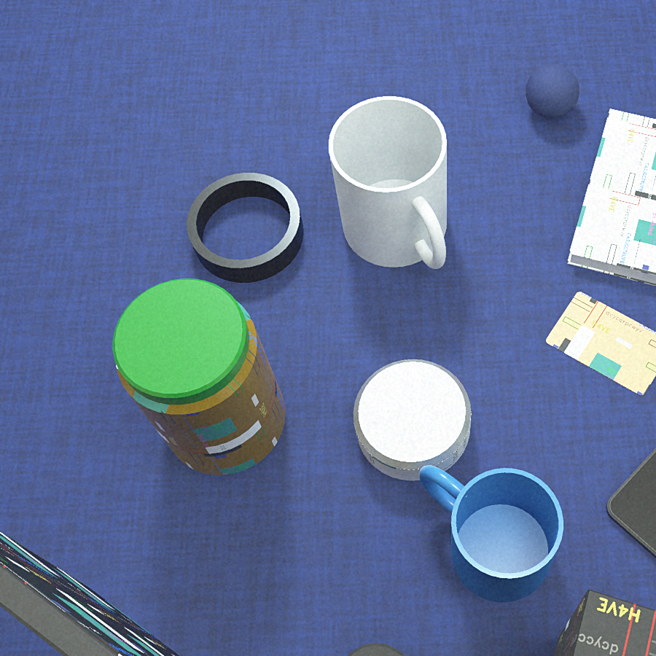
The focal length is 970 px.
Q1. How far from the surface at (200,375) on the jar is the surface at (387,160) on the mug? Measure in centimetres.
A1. Around 28.8 cm

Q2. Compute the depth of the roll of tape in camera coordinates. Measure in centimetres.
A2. Around 81.4 cm

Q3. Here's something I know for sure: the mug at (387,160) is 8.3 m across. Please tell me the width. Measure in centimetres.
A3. I think there's been a mix-up: it looks like 8.3 cm, not 8.3 m.

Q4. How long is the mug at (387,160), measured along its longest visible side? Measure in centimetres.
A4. Around 13.4 cm

